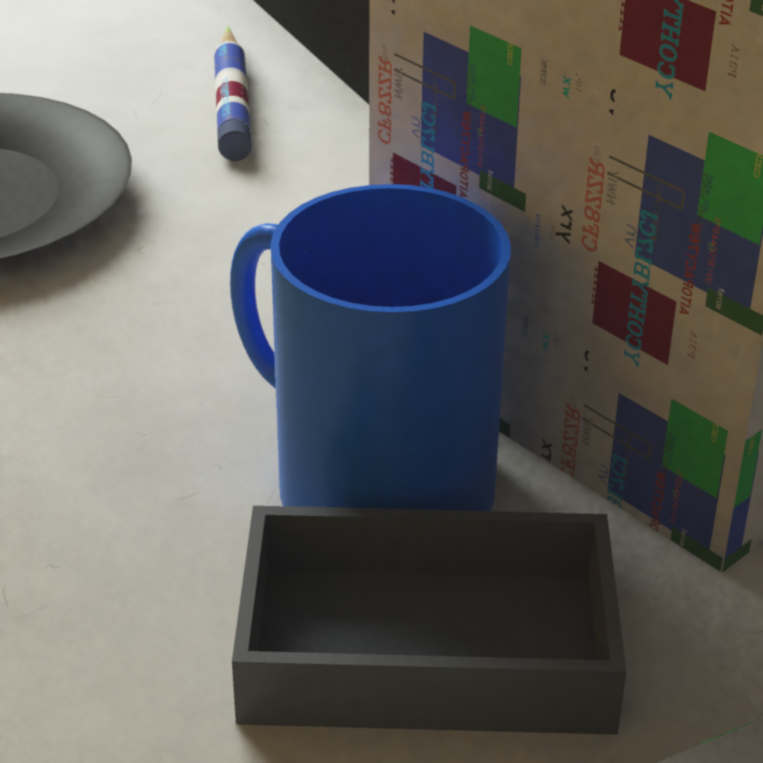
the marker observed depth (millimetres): 874
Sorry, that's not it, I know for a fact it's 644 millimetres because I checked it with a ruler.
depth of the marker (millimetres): 644
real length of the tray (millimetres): 93
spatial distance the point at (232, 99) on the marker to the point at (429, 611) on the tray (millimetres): 276
